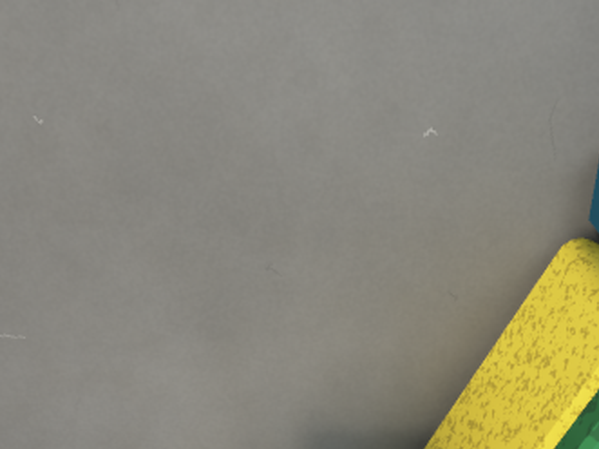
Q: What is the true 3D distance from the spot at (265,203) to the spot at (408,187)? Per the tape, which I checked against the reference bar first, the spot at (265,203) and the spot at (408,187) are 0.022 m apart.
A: 0.022 m
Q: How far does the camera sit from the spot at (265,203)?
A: roughly 0.127 m
